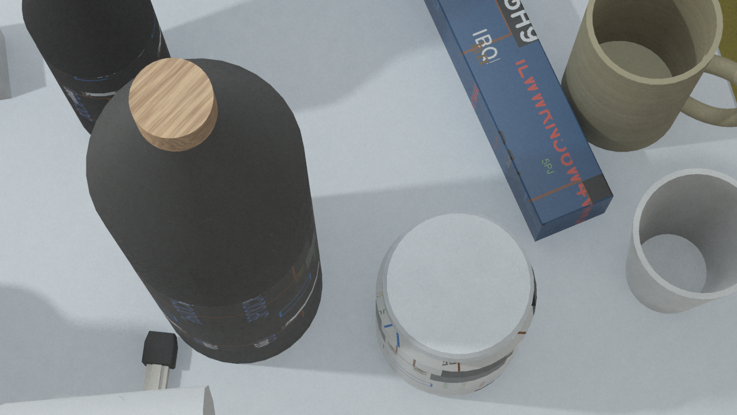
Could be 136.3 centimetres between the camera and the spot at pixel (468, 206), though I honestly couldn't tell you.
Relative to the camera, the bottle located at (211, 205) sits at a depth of 59.5 centimetres.
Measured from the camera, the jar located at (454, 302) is 74.1 centimetres away.
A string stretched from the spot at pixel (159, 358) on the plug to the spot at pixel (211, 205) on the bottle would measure 25.5 centimetres.
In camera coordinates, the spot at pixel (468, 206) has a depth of 86.6 centimetres.
